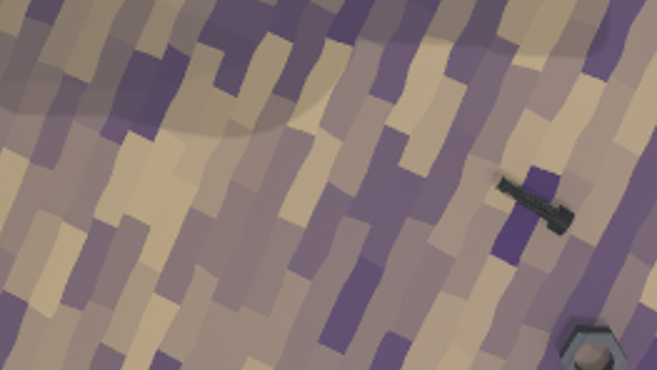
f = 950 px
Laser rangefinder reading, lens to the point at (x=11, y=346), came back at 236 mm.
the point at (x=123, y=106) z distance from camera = 223 mm
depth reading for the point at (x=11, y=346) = 236 mm
